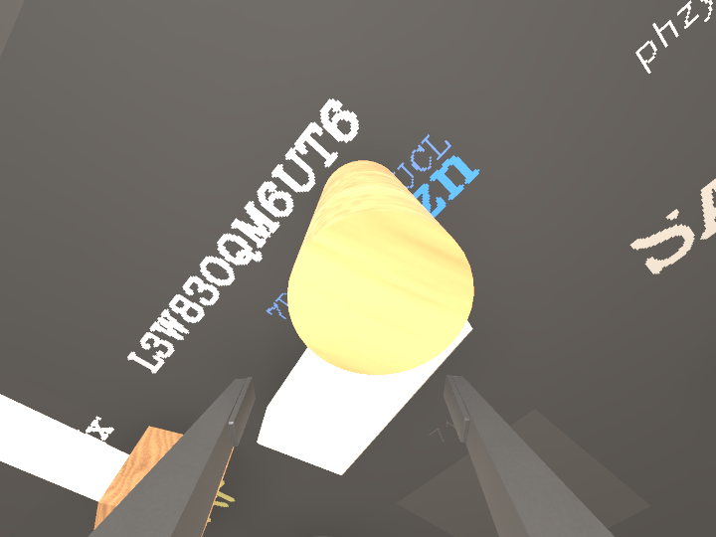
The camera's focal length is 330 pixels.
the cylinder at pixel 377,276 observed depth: 5 cm
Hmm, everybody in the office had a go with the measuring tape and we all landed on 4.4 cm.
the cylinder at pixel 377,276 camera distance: 4.4 cm
